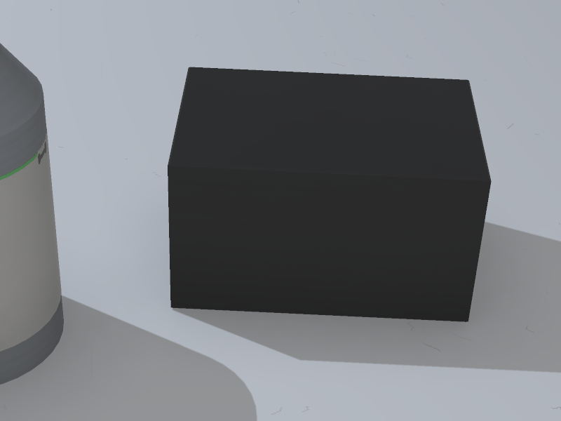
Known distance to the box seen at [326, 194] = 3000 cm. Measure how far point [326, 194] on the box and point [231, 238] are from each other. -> 4 cm
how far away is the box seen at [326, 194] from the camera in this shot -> That 3000 cm doesn't fit this picture. I'd estimate 42 cm.
